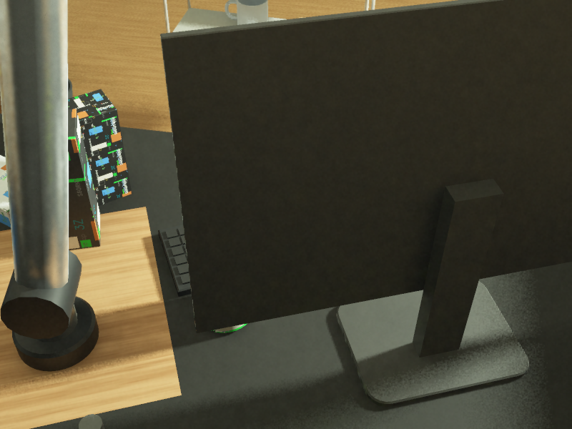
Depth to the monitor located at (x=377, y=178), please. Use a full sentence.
The scene depth at the monitor located at (x=377, y=178) is 73.4 cm.

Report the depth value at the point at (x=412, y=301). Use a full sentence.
The distance from the camera to the point at (x=412, y=301) is 100 cm.

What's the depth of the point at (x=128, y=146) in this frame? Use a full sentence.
The depth of the point at (x=128, y=146) is 126.2 cm.

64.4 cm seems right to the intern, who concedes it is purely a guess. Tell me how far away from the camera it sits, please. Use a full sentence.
The range from the camera to the point at (x=128, y=146) is 126.2 cm.

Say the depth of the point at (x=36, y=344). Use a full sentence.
Relative to the camera, the point at (x=36, y=344) sits at a depth of 90.9 cm.

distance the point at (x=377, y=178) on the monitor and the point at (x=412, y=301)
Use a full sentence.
A string stretched from the point at (x=377, y=178) on the monitor to the point at (x=412, y=301) would measure 31.9 cm.

